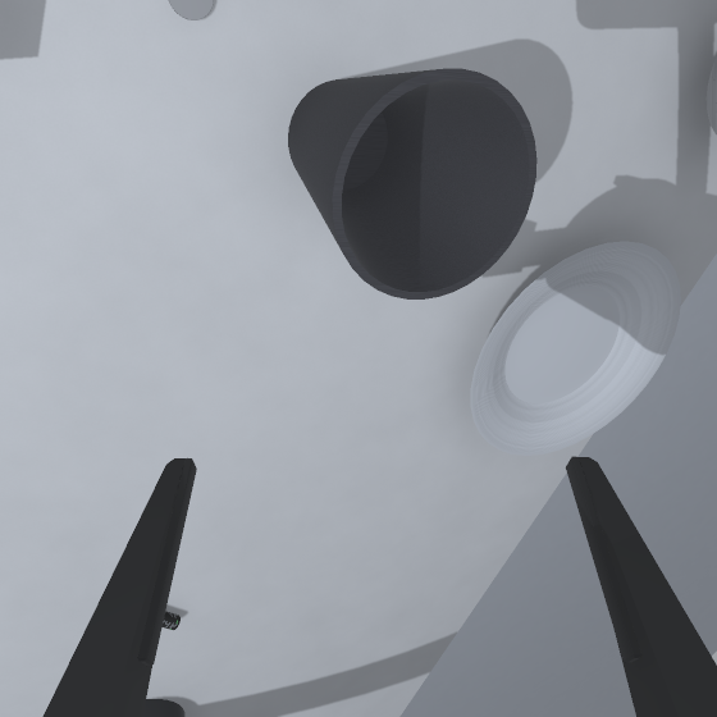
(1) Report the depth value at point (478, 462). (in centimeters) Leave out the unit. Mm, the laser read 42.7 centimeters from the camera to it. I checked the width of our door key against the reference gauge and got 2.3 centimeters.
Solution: 42.7
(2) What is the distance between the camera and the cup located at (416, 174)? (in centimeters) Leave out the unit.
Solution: 24.2
